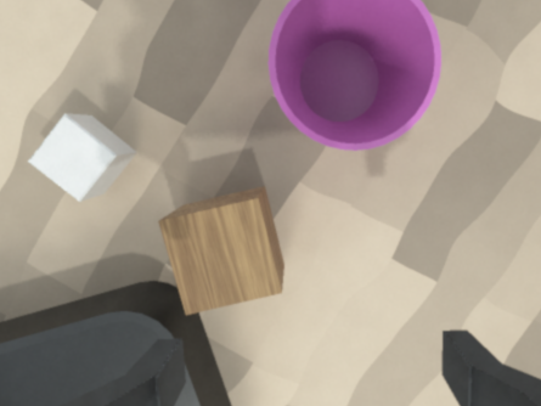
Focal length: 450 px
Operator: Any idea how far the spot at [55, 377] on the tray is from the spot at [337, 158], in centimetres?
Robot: 23 cm
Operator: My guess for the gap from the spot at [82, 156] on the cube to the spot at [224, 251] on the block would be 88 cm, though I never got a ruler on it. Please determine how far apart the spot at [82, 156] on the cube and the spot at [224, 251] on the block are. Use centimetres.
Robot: 9 cm
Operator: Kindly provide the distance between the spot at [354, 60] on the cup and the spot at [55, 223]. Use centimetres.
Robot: 21 cm
